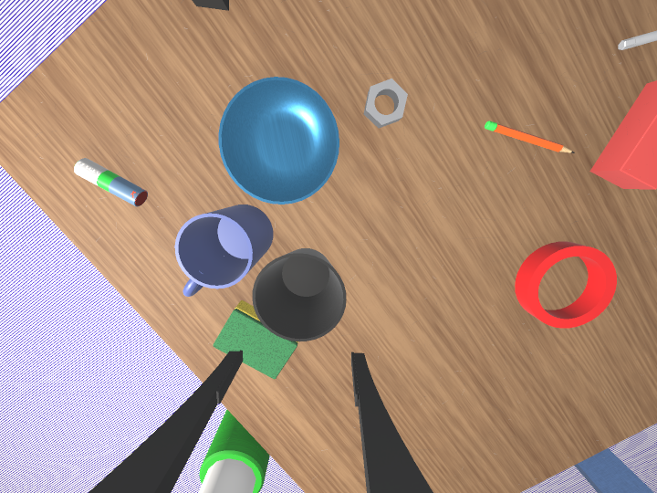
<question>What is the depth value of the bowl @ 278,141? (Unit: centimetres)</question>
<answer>32.1 cm</answer>
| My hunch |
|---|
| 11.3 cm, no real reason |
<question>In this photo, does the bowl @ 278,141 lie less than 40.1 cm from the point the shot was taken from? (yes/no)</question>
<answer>yes</answer>
